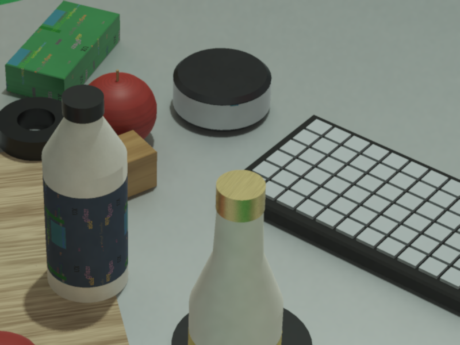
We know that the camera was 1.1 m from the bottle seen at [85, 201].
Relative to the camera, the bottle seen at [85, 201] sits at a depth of 1.1 m.
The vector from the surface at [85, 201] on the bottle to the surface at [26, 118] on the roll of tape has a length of 0.2 m.
